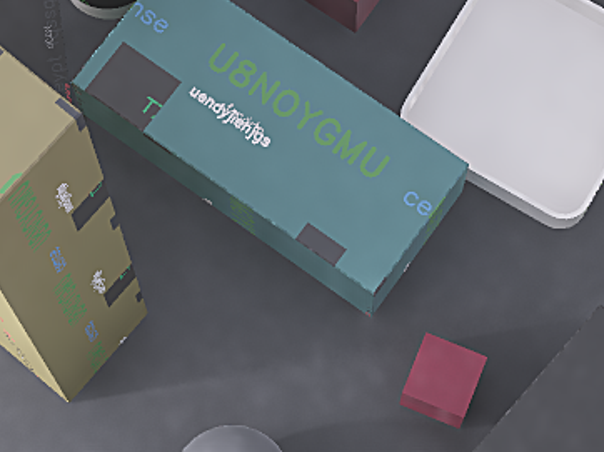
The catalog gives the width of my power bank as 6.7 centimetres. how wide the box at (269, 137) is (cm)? My estimate is 8.9 centimetres.
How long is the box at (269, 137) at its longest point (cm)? 18.5 centimetres, roughly.
